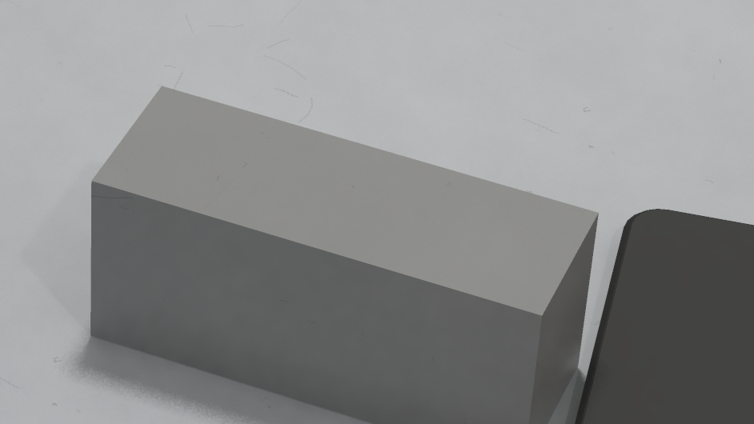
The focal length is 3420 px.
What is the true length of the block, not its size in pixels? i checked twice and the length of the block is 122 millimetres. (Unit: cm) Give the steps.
Real size = 12.2 cm, as given
There's nothing to calculate: the length is 12.2 cm.
